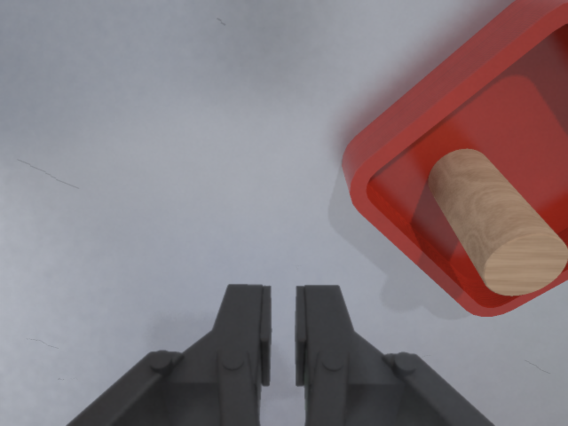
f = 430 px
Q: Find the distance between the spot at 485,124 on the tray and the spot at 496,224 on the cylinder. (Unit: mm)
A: 65mm
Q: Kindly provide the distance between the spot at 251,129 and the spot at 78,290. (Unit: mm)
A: 157mm
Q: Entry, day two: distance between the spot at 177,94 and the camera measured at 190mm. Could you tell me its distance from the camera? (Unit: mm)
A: 190mm
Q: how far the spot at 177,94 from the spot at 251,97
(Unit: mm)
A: 33mm
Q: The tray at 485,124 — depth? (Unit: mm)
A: 199mm
